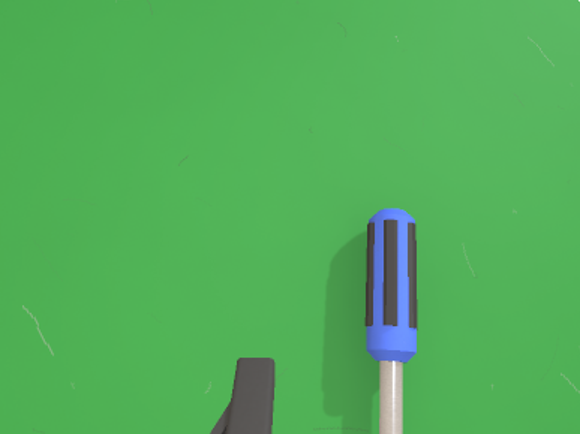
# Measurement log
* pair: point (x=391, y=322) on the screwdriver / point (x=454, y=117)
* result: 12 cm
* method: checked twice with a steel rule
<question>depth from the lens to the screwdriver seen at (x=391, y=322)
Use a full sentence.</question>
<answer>In camera coordinates, the screwdriver seen at (x=391, y=322) has a depth of 20.1 cm.</answer>
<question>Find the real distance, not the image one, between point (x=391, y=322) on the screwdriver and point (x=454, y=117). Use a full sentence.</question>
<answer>As the crow flies, point (x=391, y=322) on the screwdriver to point (x=454, y=117) is 12 cm.</answer>
